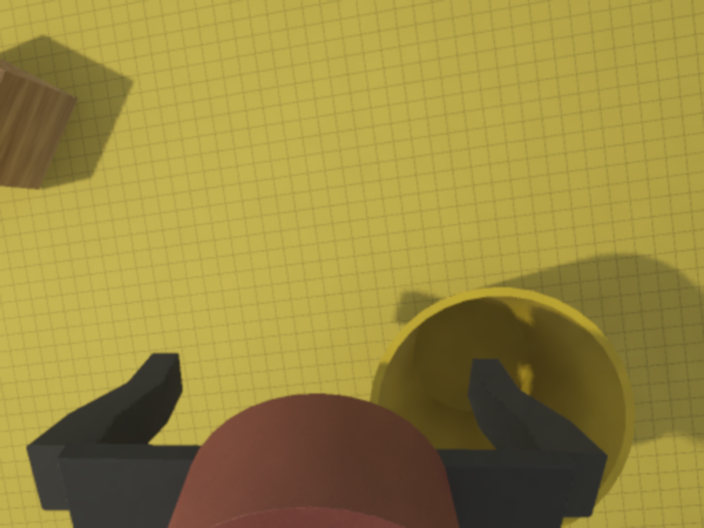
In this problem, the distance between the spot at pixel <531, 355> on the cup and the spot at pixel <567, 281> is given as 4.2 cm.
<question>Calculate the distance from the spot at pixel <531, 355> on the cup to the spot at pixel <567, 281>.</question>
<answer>I'll go with the given 4.2 cm.</answer>
